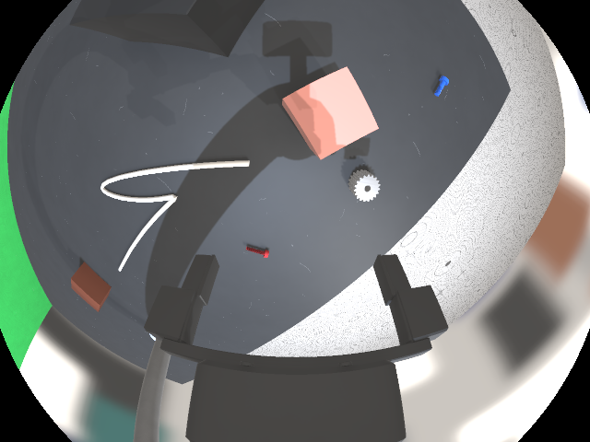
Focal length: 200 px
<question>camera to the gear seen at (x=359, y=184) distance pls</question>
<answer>7.2 inches</answer>
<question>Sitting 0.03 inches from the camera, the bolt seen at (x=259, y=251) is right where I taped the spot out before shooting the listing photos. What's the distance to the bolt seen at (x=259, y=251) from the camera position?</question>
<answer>I think there's been a mix-up: it looks like 9.1 inches, not 0.03 inches.</answer>
